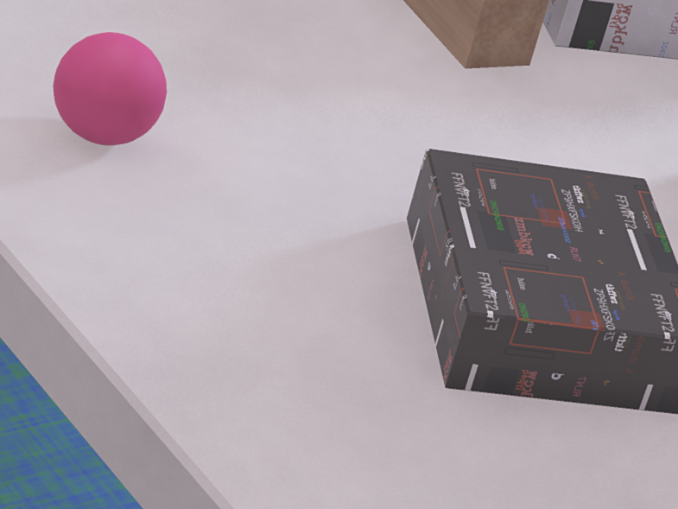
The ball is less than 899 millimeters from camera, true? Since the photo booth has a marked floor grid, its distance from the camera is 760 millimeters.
Yes.
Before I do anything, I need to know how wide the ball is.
36 millimeters.
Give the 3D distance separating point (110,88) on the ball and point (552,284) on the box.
155 millimeters.
